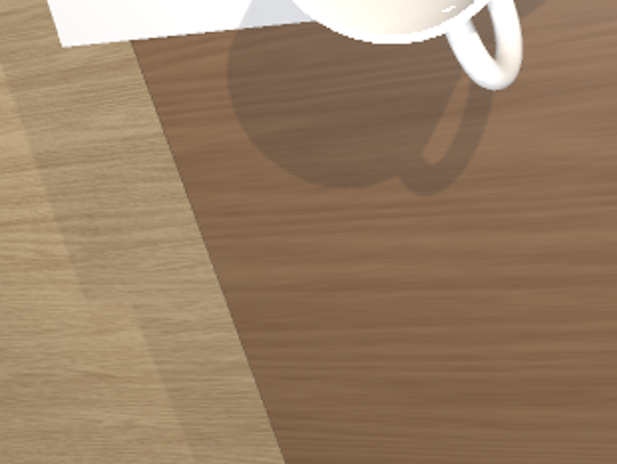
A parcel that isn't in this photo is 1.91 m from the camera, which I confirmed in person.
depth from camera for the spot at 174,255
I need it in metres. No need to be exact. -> 1.48 m.
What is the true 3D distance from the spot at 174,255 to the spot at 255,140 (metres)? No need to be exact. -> 1.02 m.
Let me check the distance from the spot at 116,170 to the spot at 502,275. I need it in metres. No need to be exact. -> 1.04 m.
